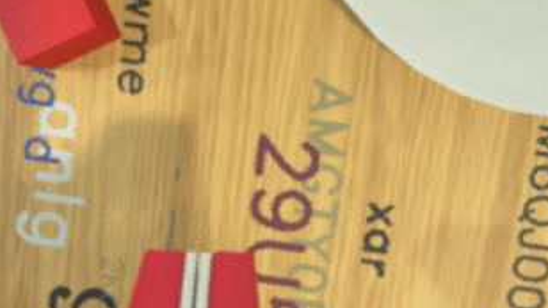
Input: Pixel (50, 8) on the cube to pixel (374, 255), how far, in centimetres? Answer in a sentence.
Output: The distance is about 11.5 centimeters.
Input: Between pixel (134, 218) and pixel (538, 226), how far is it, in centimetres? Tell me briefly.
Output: Straight line: 12.2 centimeters.
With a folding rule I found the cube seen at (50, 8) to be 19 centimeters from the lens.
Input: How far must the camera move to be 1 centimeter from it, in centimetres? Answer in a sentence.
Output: It works out to 18 centimeters.
